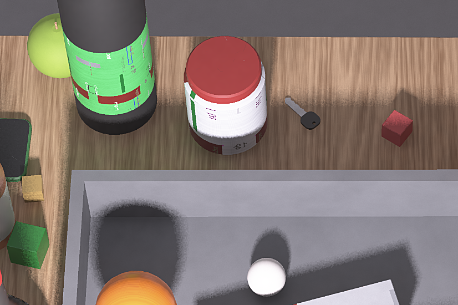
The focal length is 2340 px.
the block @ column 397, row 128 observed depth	250 centimeters.
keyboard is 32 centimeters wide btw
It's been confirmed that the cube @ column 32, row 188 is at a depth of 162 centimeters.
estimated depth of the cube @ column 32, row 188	162 centimeters.
